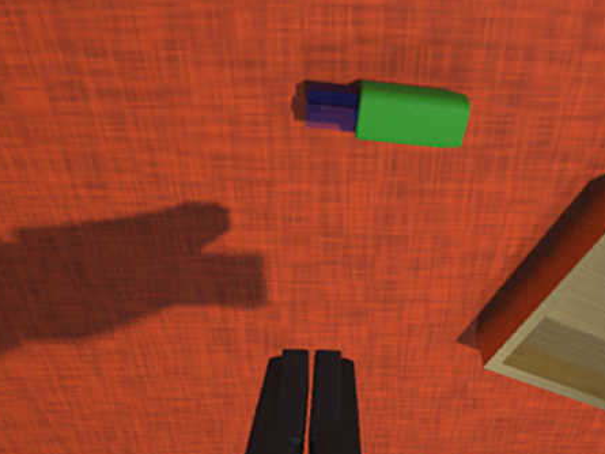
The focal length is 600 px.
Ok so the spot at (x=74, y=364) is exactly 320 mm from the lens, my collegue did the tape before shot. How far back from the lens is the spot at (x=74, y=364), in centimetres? 32 cm
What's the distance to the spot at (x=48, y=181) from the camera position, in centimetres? 25.6 cm
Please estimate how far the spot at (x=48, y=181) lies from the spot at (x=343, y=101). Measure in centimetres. 12.8 cm
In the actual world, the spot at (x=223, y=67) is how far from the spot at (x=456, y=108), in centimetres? 8.5 cm
